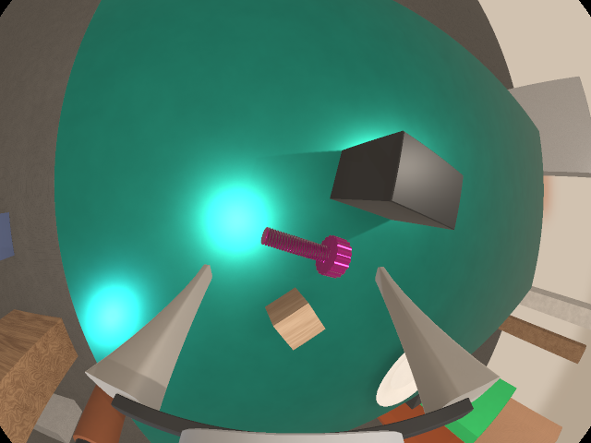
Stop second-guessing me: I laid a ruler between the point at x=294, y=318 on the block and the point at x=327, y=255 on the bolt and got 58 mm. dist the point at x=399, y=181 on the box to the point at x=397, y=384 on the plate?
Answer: As the crow flies, the point at x=399, y=181 on the box to the point at x=397, y=384 on the plate is 348 mm.
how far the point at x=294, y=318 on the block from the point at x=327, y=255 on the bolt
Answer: Taking depth into account, the point at x=294, y=318 on the block and the point at x=327, y=255 on the bolt are 58 mm apart.
